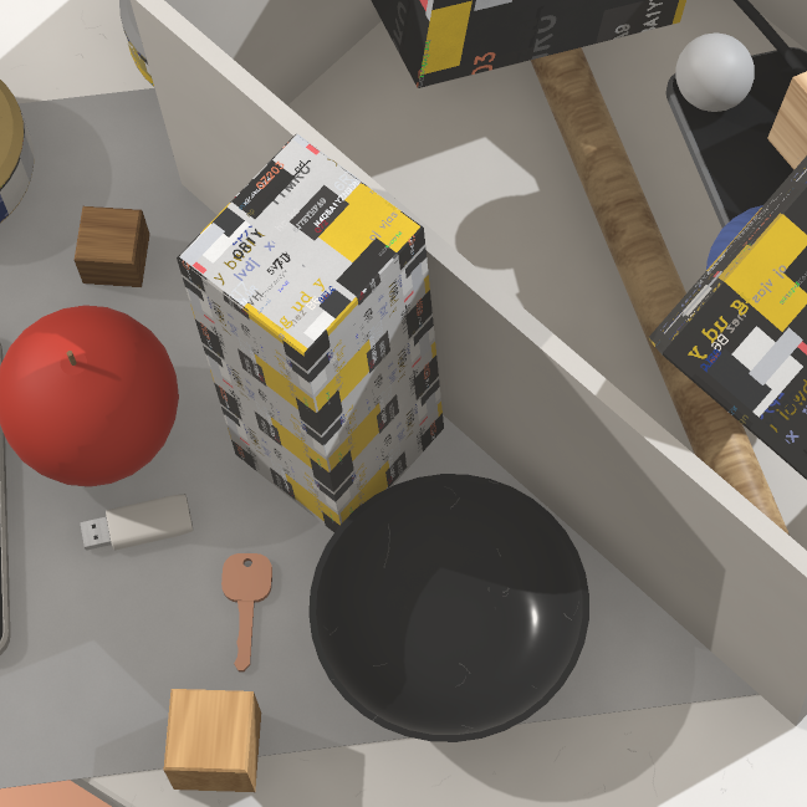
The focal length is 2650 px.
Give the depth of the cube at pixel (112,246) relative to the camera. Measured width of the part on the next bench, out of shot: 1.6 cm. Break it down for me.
Real span ≈ 3.1 cm
Endpoints: (78, 244), (147, 249)
Span in pixels = √((147 - 78)² + (249 - 244)²) = 69 px
Distance from the camera = focal length · real span / span in pixels = 2650 · 3.1 / 69 = 119.1 cm
